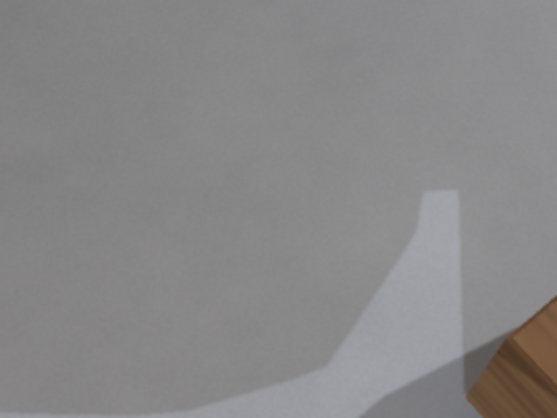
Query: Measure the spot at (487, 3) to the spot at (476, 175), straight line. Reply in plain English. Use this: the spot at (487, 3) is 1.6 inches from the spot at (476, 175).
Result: The 3D distance between the spot at (487, 3) and the spot at (476, 175) comes to 1.6 inches.
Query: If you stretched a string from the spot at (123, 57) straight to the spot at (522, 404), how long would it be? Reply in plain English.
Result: Between the spot at (123, 57) and the spot at (522, 404), the distance is 3.9 inches.
